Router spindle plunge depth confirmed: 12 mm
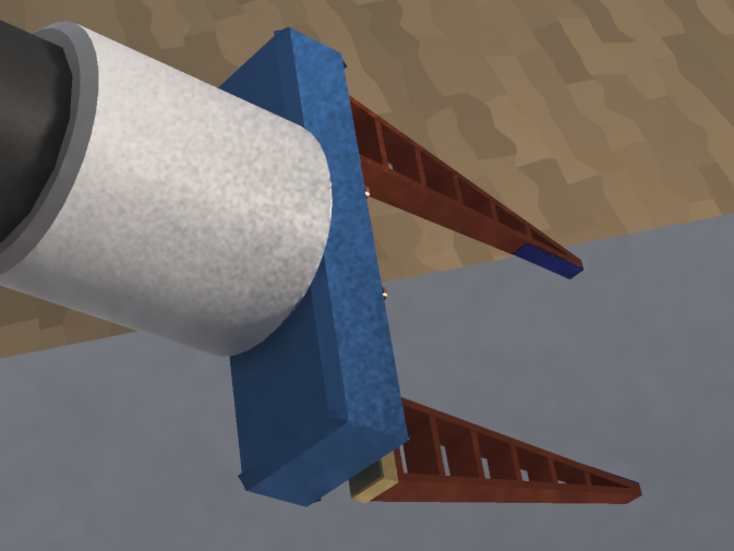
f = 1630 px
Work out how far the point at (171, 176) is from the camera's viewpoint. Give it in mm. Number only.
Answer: 380
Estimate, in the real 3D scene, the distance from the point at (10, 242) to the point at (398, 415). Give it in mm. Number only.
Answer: 103
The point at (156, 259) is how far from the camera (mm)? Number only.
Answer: 384
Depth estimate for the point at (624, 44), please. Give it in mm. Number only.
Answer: 2599
